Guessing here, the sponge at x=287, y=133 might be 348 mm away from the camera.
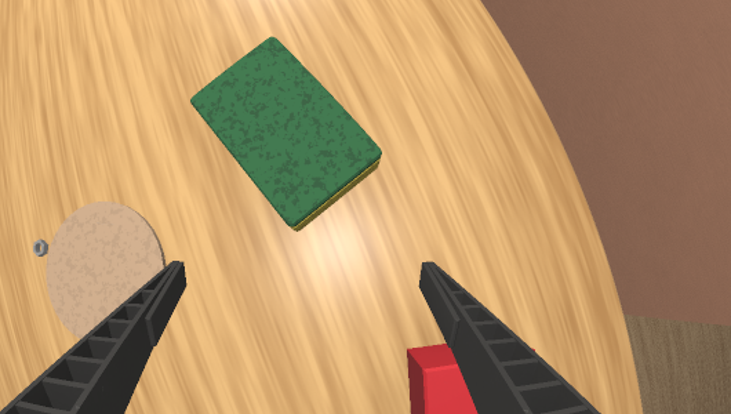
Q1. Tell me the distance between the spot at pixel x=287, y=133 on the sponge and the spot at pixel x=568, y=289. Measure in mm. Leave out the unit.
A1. 176

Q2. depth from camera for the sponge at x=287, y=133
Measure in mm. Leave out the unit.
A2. 197

